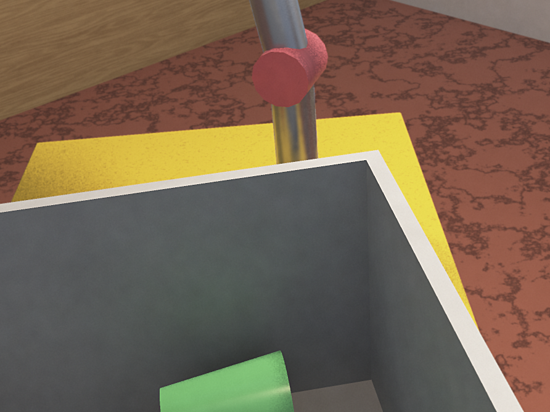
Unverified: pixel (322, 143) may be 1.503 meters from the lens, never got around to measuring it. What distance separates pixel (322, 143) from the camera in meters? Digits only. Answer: 1.121
